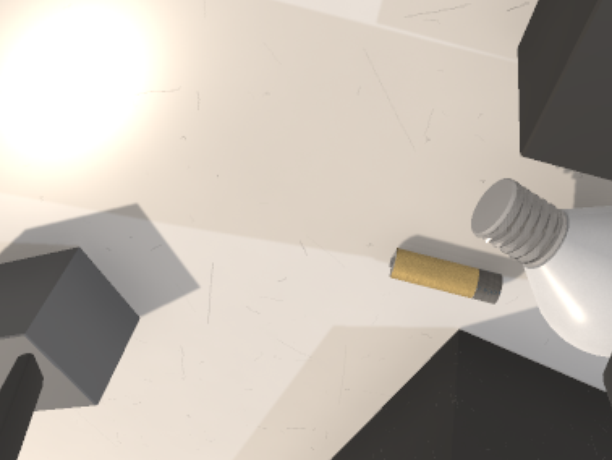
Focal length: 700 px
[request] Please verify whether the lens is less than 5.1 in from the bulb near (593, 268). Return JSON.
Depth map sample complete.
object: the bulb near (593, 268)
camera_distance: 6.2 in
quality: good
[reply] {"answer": false}
